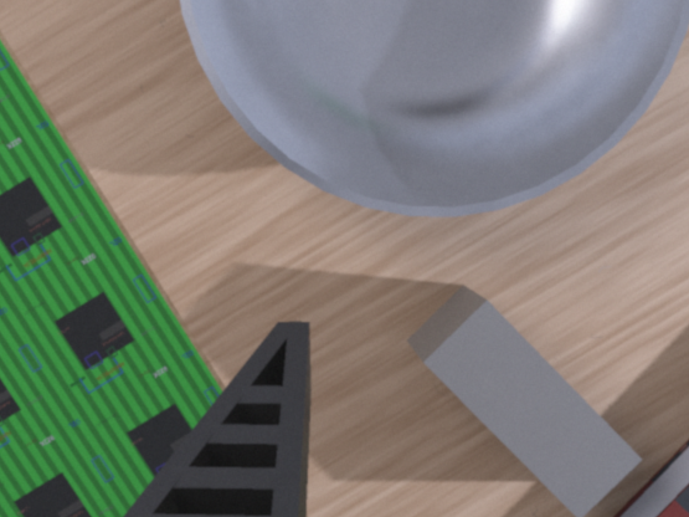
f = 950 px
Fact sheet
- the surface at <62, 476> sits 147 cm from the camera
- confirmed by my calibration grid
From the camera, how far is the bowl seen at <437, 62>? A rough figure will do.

The distance from the camera to the bowl seen at <437, 62> is 42 cm.

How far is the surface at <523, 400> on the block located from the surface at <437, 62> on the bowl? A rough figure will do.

The surface at <523, 400> on the block and the surface at <437, 62> on the bowl are 15 cm apart.

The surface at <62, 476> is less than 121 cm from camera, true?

No

